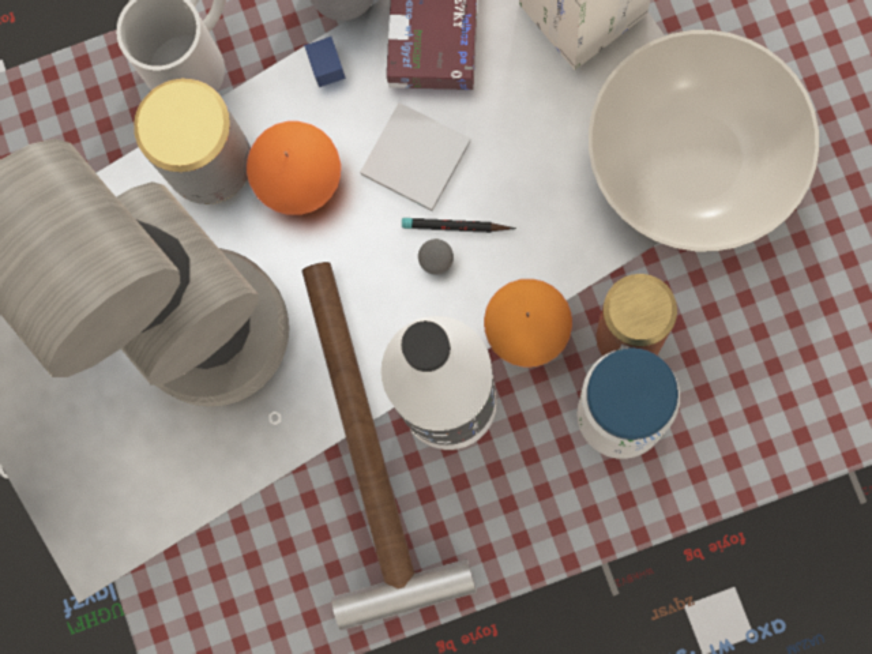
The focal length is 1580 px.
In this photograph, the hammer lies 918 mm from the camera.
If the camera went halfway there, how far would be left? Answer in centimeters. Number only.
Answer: 45.9
